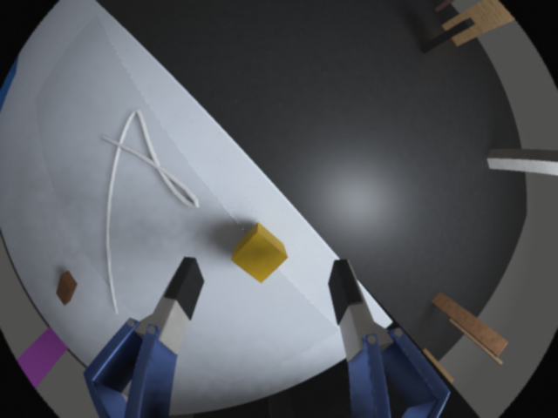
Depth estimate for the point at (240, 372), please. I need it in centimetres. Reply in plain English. The range from the camera to the point at (240, 372) is 21.1 cm.
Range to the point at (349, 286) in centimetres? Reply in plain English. The z-distance from the camera to the point at (349, 286) is 9.5 cm.
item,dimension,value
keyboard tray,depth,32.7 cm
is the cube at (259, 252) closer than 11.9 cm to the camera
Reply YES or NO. NO
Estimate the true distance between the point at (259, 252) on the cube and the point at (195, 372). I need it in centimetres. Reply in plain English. The Euclidean distance from the point at (259, 252) on the cube to the point at (195, 372) measures 27.8 cm.
